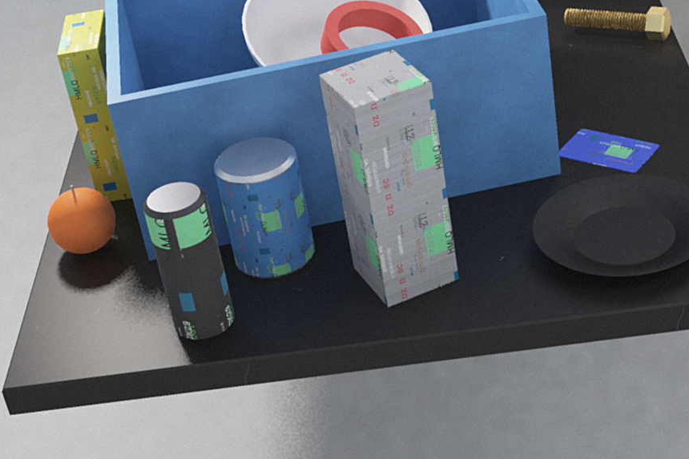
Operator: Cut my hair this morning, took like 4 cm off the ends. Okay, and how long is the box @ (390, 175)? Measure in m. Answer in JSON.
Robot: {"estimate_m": 0.21}
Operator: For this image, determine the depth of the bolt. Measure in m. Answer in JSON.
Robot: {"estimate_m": 1.65}
